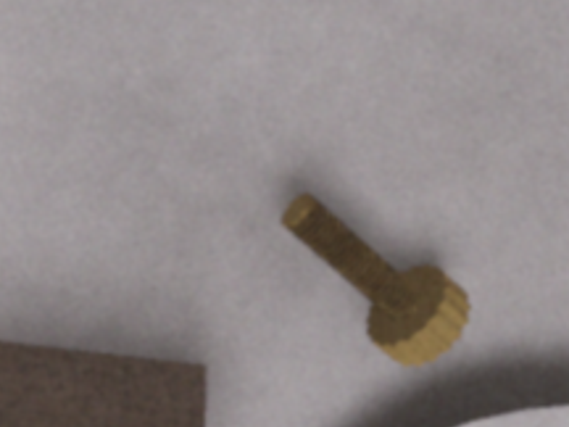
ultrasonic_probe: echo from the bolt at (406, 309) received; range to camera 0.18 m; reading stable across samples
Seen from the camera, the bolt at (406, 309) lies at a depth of 0.18 m.
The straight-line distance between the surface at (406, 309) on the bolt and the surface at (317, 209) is 0.039 m.
